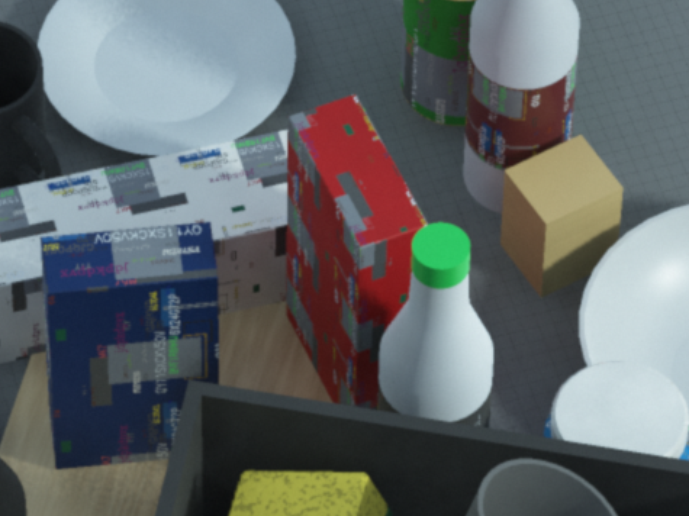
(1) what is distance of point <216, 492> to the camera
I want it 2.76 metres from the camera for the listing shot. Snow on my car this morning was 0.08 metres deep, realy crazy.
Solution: 3.03 metres
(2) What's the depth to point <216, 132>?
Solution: 3.27 metres
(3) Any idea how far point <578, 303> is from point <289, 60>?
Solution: 0.23 metres
